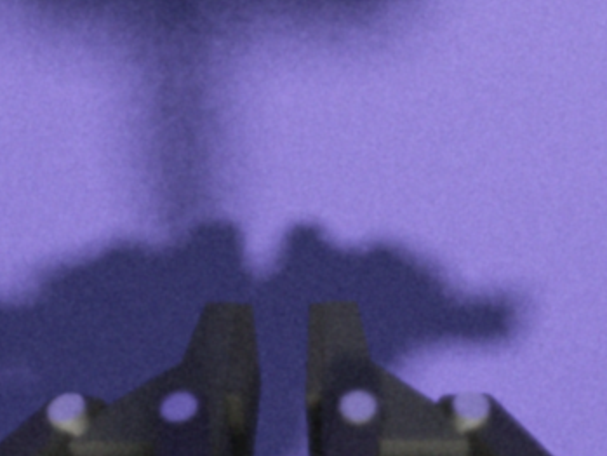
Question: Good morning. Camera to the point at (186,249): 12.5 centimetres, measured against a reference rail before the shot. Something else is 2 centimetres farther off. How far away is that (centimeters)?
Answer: 14.5 centimetres

